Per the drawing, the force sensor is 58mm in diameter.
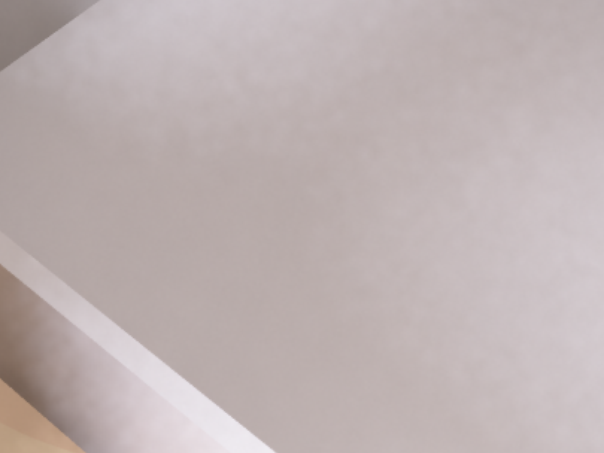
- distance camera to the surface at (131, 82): 424mm
